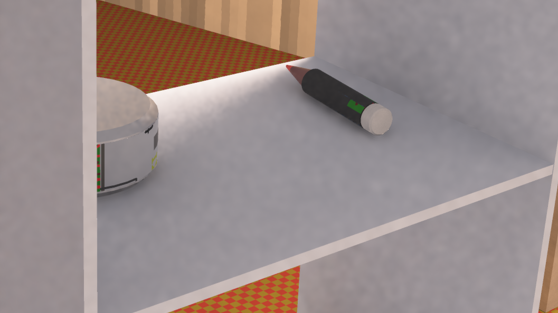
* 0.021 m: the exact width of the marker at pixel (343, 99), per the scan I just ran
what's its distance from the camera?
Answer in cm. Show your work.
True size ≈ 2.1 cm (your figure)
Opposite edges: (330, 108), (344, 84)
Size in the image = √((344 - 330)² + (108 - 84)²) = 28 px
Focal length ≈ 1260 px
Depth = focal length × true size / size in the image = 1260 × 2.1 / 28 = 94.5 cm
